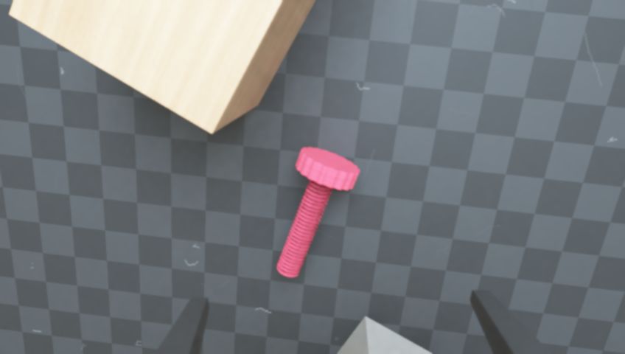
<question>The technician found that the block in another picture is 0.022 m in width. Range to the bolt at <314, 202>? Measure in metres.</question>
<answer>Roughly 0.16 m from the viewpoint.</answer>
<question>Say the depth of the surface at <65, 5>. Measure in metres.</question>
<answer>About 0.101 m from the camera.</answer>
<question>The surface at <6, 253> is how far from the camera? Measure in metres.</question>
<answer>It's 0.195 m away.</answer>
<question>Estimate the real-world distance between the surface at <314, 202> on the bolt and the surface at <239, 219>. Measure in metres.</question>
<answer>That's roughly 0.04 m.</answer>
